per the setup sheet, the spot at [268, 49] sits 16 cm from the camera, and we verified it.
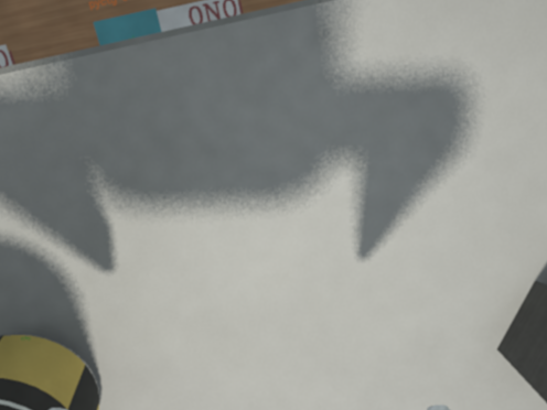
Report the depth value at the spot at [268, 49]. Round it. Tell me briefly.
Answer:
The depth of the spot at [268, 49] is 16 cm.
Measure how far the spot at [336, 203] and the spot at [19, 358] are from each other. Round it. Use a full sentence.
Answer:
The vector from the spot at [336, 203] to the spot at [19, 358] has a length of 12 cm.
